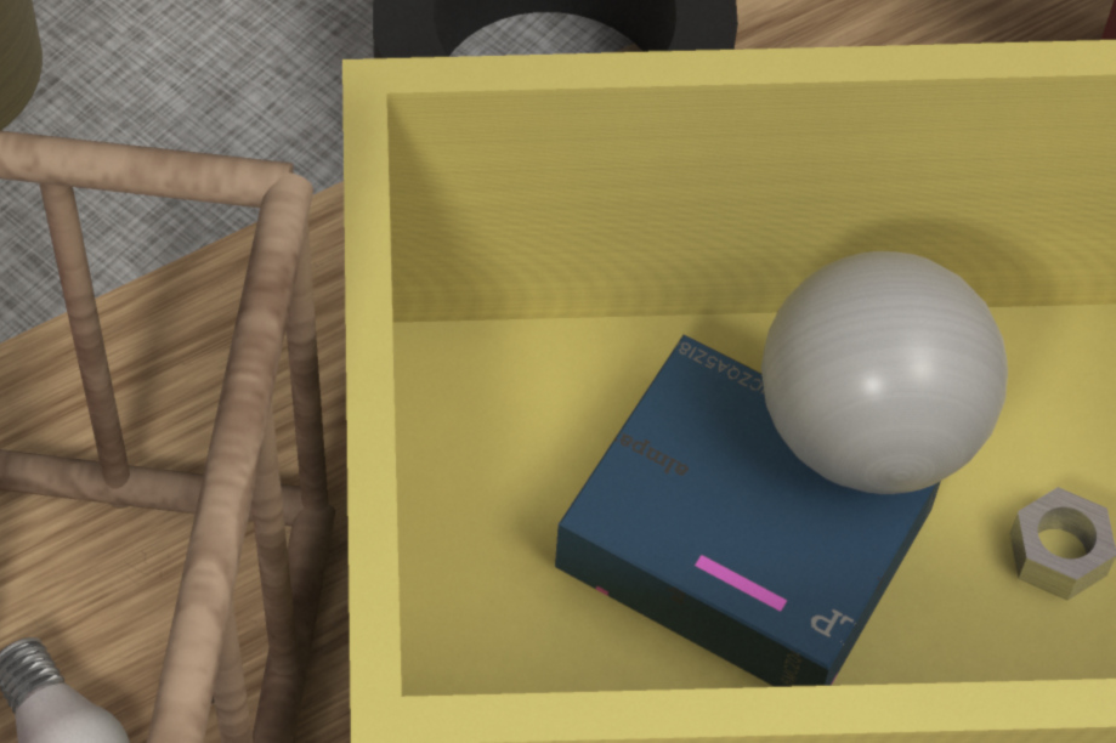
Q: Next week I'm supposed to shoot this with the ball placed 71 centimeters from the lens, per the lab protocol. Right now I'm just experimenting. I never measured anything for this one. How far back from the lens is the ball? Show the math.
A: Actual size ≈ 6.5 cm
Opposite edges: (798, 286), (970, 458)
Size in pixels = sqrt((970 - 798)^2 + (458 - 286)^2) = 243 px
Focal length ≈ 2620 px
Distance = focal length * actual size / size in pixels = 2620 * 6.5 / 243 = 70.1 cm
